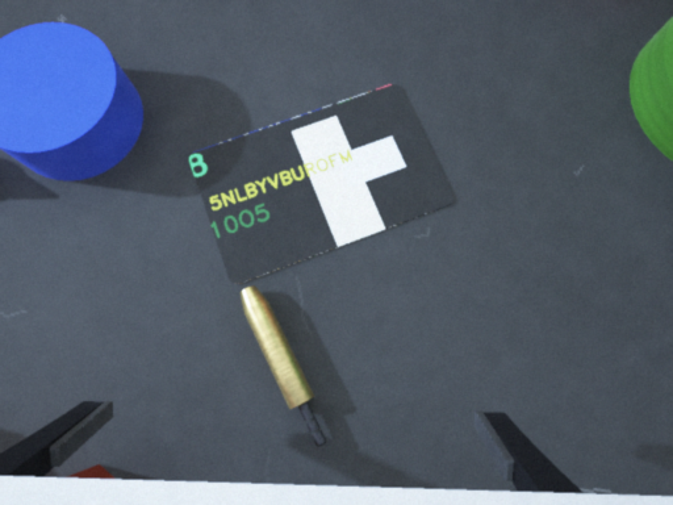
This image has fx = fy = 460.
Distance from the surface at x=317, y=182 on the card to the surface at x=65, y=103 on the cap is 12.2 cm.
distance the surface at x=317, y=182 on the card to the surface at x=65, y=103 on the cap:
12.2 cm.
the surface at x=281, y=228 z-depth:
22.7 cm.
